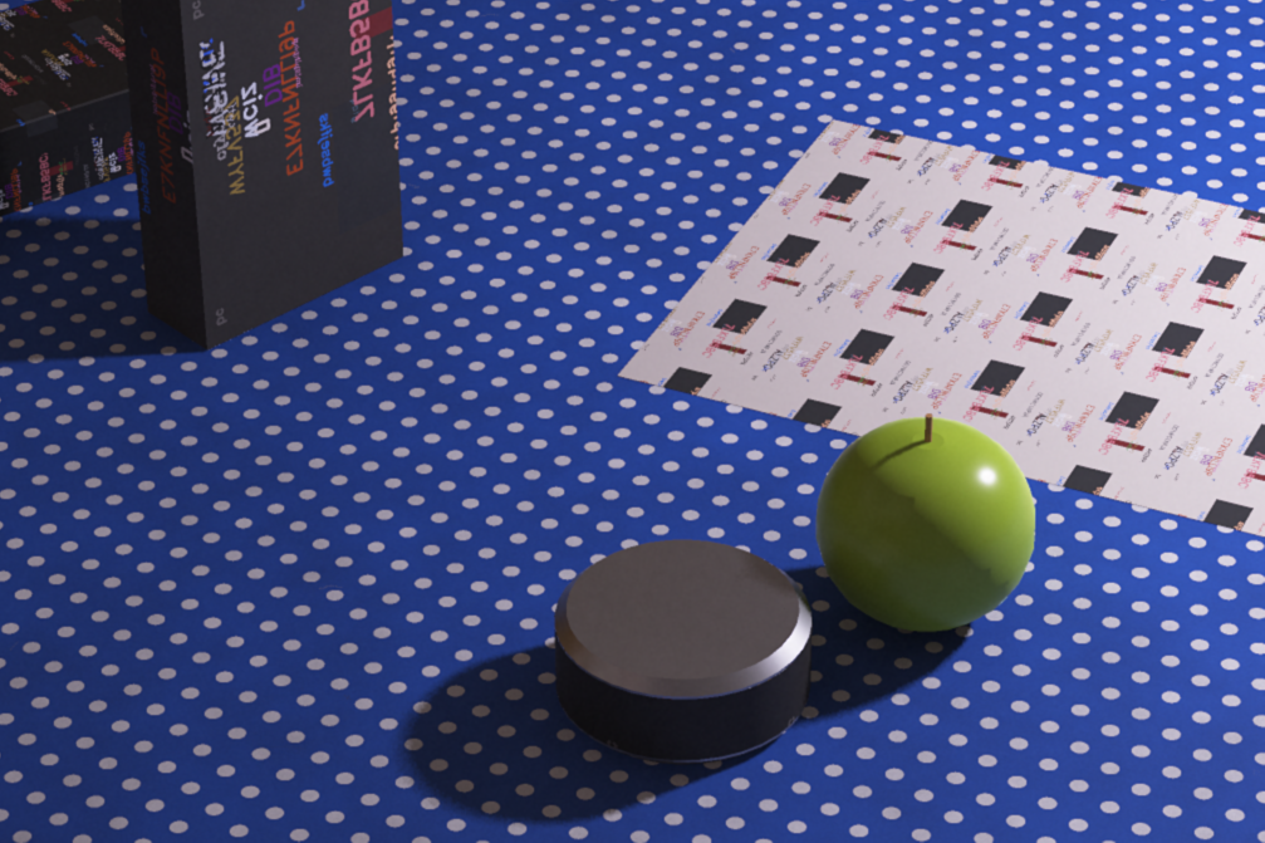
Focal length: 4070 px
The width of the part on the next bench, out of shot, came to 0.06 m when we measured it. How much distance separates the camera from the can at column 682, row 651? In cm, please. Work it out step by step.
True size: about 8.3 cm
Edge pixels: (555, 652), (810, 652)
Size in the image = 810 - 555 = 255 px
Distance from the camera = focal length * true size / size in the image = 4070 * 8.3 / 255 = 132.5 cm
